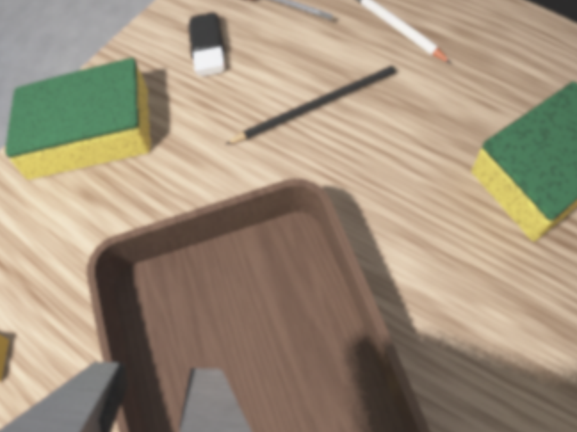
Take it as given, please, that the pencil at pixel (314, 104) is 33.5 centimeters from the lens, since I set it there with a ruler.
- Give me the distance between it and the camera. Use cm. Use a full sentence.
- The camera depth at the pencil at pixel (314, 104) is 33.5 centimeters.
